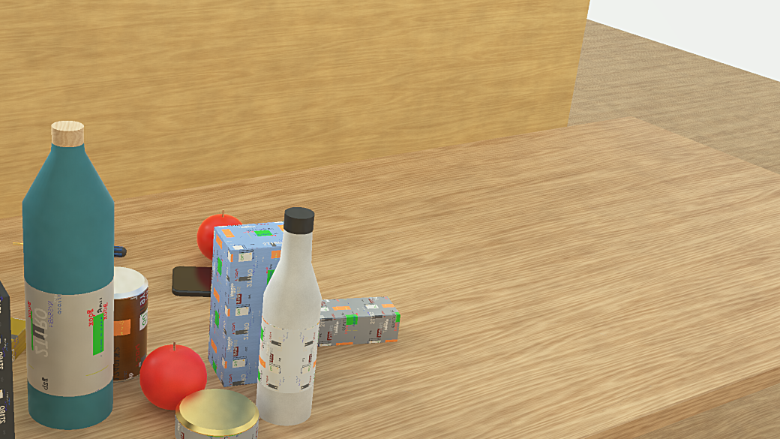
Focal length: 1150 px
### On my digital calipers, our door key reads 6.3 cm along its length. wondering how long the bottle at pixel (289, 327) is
23.7 cm

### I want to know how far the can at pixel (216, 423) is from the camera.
114.7 cm

